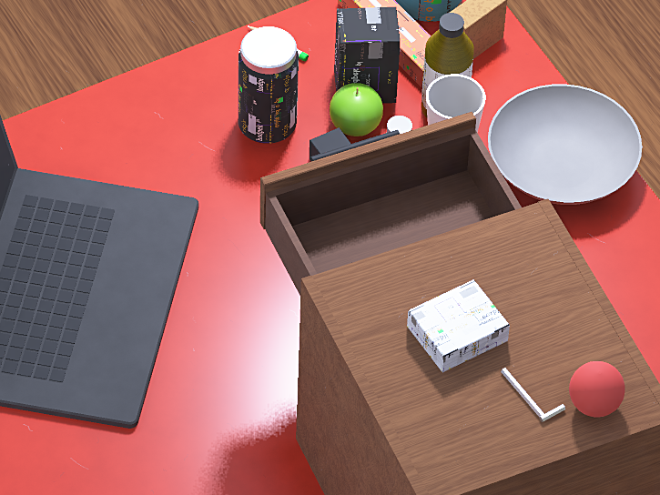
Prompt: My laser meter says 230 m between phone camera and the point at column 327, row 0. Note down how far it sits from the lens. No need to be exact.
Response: I think there's been a mix-up: it looks like 4.2 m, not 230 m.

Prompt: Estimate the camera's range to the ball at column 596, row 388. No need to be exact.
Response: Roughly 3.4 m.

